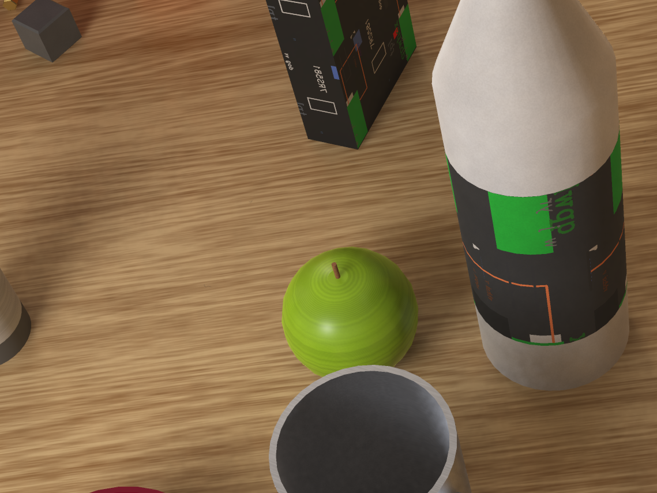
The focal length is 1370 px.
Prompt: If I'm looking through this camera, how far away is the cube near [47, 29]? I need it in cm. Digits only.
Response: 90

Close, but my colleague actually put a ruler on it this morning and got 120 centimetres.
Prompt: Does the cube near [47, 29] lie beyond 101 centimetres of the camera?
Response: yes

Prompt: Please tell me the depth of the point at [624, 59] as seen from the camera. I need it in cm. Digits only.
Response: 109

